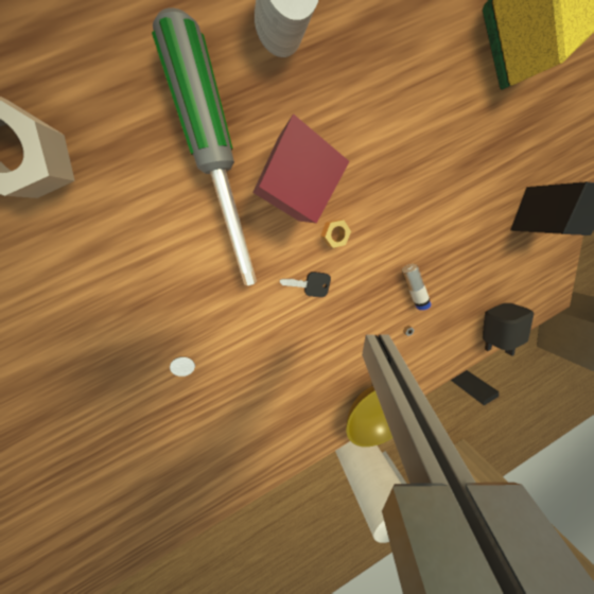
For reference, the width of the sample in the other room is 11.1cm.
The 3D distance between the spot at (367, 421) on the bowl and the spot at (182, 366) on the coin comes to 22.7cm.
